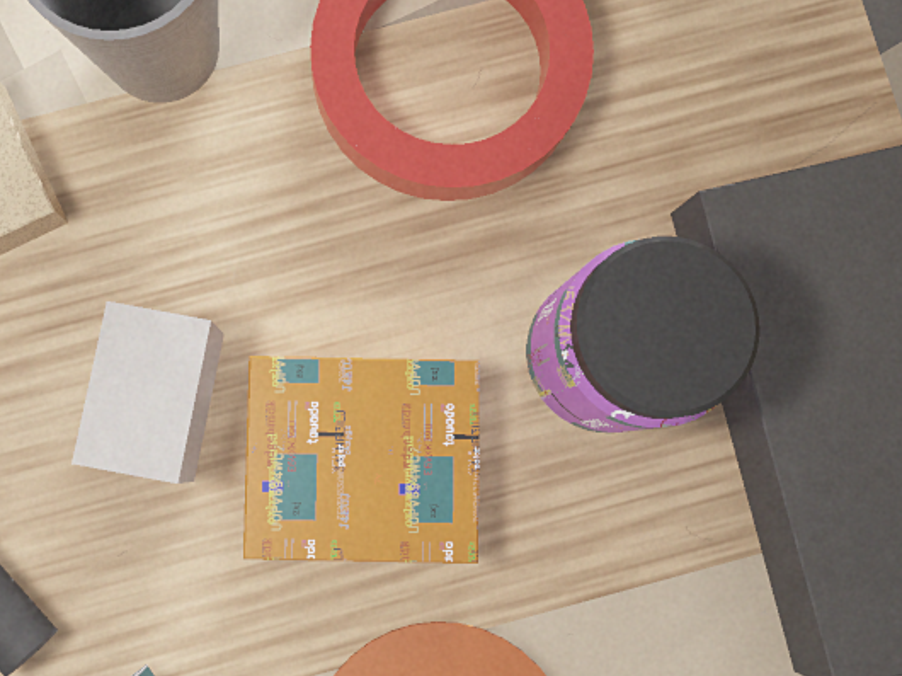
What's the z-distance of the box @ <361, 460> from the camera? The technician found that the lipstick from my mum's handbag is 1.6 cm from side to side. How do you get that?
True span ≈ 8.4 cm
Edge pixels: (247, 457), (476, 461)
Apparent span = √((476 − 247)² + (461 − 457)²) = 229 px
Focal length ≈ 1200 px
Distance = focal length × true span ÷ apparent span = 1200 × 8.4 ÷ 229 = 44.0 cm
